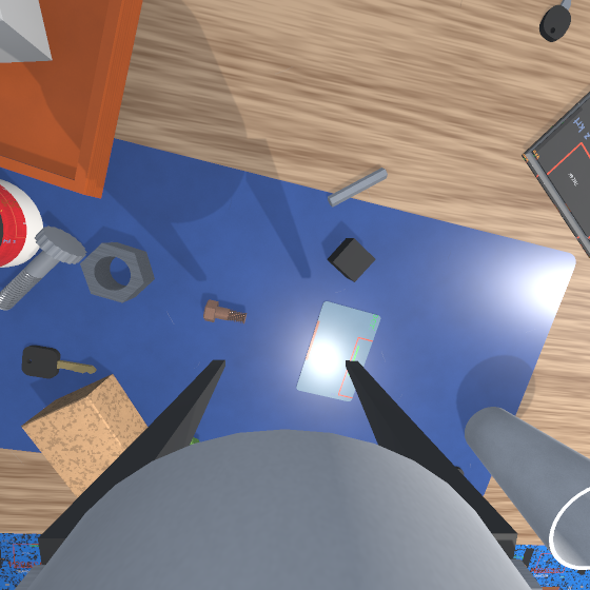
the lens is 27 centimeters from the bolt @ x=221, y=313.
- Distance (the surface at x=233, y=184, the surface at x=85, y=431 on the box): 26 centimeters.
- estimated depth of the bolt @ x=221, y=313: 27 centimeters.
